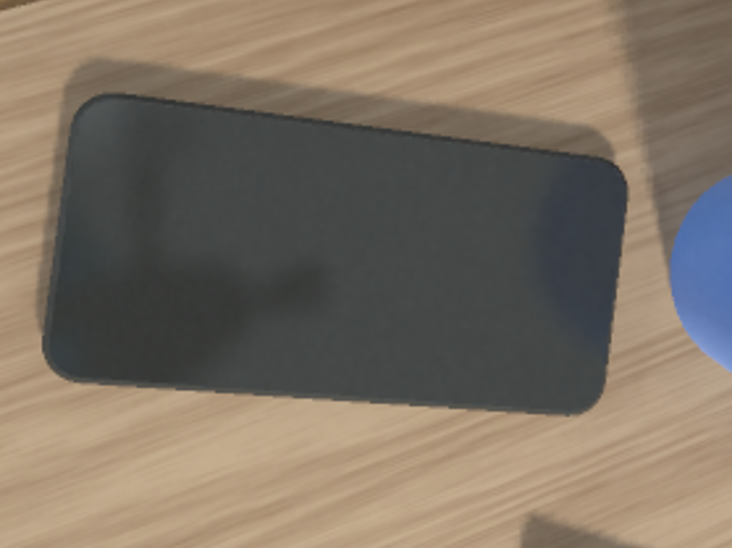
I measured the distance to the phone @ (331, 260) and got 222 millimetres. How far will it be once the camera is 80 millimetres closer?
142 millimetres

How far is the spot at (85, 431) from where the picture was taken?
about 224 millimetres

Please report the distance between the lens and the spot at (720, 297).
about 215 millimetres

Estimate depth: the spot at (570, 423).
about 245 millimetres

